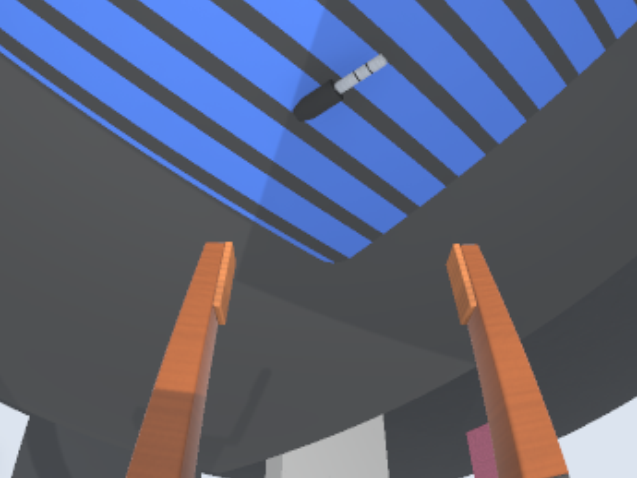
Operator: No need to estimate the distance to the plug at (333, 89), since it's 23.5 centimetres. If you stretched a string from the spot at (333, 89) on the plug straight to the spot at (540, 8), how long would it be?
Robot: 13.5 centimetres
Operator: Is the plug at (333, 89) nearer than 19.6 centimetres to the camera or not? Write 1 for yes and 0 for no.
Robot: 0
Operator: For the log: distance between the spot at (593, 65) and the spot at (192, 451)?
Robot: 30.4 centimetres
